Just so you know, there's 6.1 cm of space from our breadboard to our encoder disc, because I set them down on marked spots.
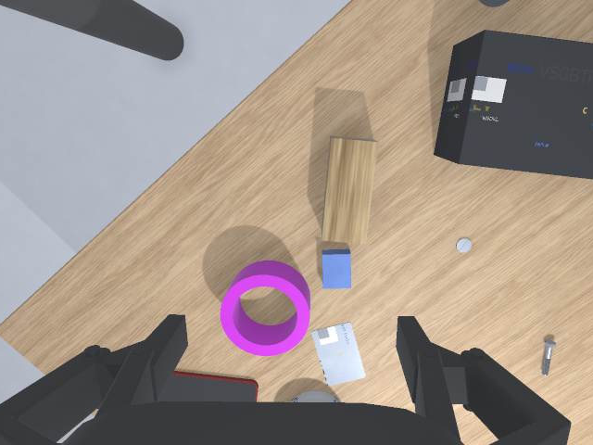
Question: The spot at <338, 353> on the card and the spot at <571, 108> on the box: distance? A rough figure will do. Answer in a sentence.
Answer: The vector from the spot at <338, 353> on the card to the spot at <571, 108> on the box has a length of 39 cm.

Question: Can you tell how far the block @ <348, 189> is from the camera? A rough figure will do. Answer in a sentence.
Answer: The depth of the block @ <348, 189> is 45 cm.

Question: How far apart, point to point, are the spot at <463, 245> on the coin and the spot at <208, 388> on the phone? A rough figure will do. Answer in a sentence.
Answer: A string stretched from the spot at <463, 245> on the coin to the spot at <208, 388> on the phone would measure 38 cm.

